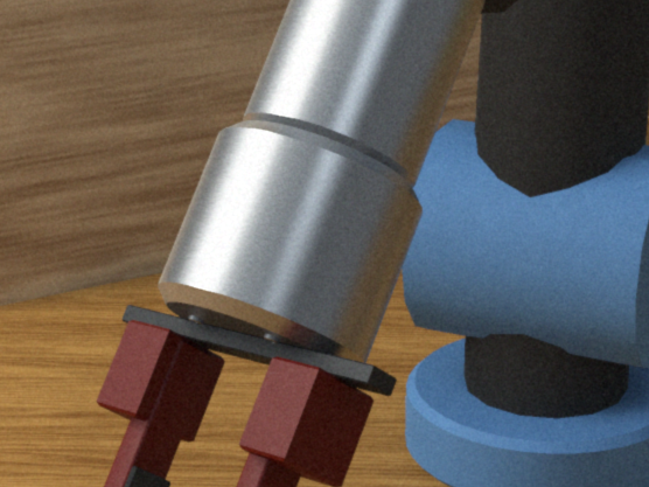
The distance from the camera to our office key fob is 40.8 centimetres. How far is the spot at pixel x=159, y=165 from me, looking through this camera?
118.5 centimetres

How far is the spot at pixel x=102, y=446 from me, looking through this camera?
99.9 centimetres

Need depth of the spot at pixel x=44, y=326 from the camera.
113.6 centimetres

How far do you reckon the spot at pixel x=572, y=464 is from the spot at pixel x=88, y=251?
36.8 centimetres

